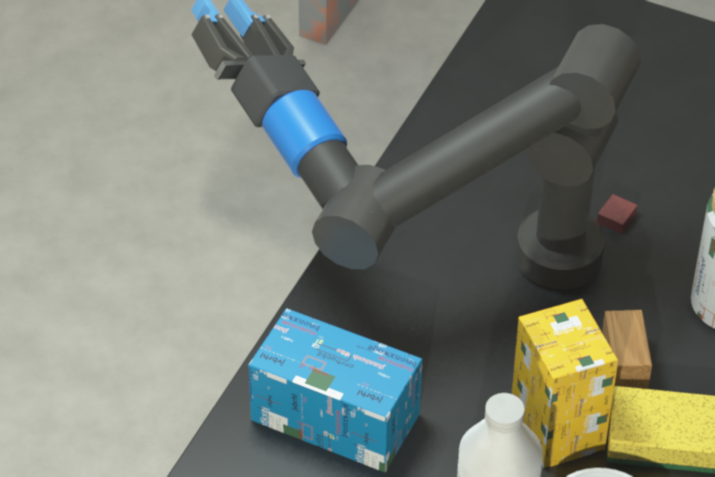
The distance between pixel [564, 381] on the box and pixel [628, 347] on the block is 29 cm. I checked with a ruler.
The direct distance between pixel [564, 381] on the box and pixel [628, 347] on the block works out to 29 cm.
